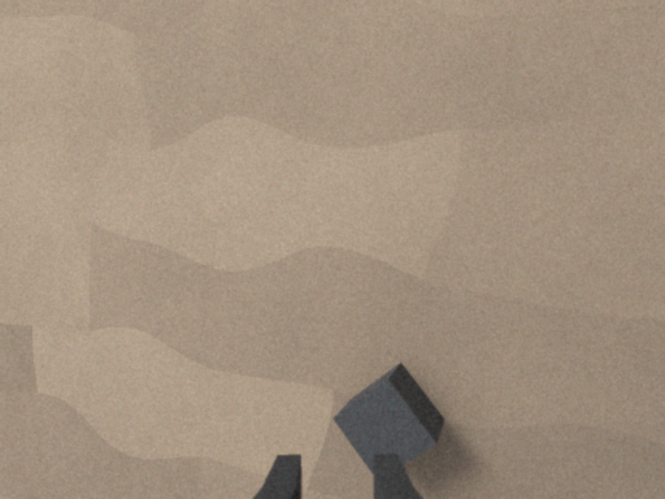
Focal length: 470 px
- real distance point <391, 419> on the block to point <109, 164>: 17.7 cm.
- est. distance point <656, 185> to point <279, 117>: 13.8 cm.
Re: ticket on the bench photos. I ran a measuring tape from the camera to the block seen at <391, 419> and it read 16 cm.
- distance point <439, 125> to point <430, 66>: 2.1 cm.
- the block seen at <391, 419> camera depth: 16 cm.
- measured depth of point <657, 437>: 15 cm.
